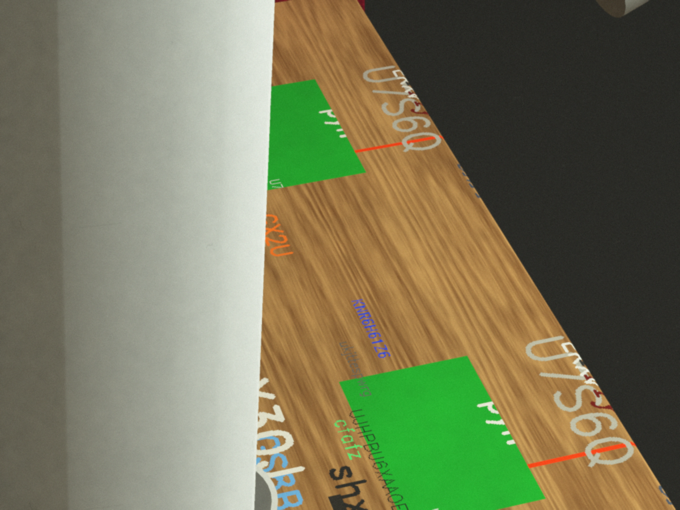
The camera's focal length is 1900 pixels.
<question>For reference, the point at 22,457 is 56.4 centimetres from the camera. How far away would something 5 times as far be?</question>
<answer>282 centimetres.</answer>
